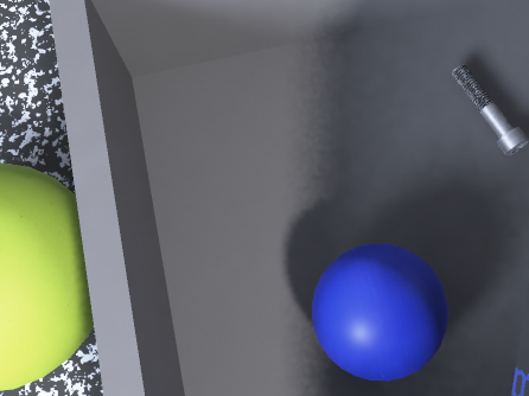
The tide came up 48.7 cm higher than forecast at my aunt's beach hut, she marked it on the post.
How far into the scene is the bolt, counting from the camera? 32.3 cm.
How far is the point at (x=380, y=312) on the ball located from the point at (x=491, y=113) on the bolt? 9 cm.
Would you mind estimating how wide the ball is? 4 cm.
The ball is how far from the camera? 27 cm.
